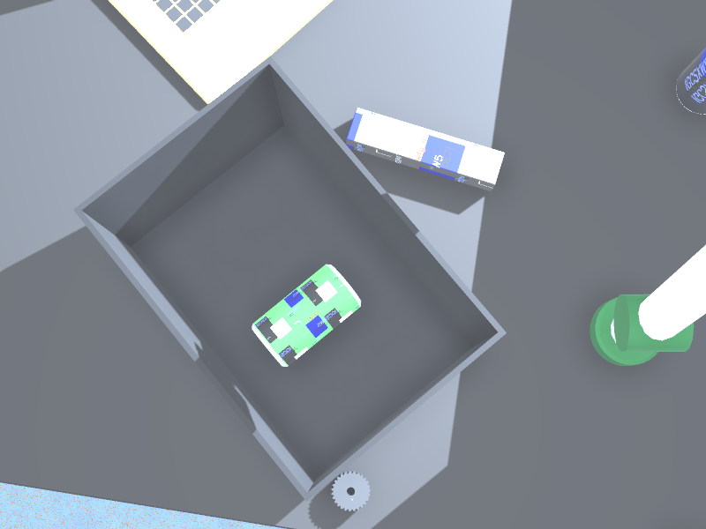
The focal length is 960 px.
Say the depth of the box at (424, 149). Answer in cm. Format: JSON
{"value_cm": 118.8}

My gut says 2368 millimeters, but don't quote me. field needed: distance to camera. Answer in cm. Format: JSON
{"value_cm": 118.8}

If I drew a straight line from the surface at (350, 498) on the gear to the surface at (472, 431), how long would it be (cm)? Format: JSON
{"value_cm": 16.9}

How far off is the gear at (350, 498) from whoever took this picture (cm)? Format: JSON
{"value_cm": 113.7}

